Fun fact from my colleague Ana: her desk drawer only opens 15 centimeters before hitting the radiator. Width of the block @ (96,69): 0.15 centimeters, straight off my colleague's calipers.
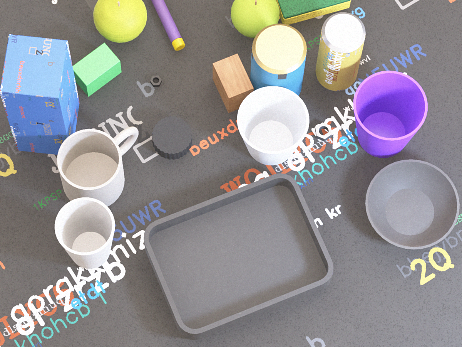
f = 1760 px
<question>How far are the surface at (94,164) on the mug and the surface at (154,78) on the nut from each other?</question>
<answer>14 centimeters</answer>
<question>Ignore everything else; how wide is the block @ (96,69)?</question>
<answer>I think there's been a mix-up: it looks like 6 centimeters, not 0.15 centimeters.</answer>
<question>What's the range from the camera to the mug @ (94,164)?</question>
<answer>220 centimeters</answer>
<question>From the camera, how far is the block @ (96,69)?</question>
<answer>220 centimeters</answer>
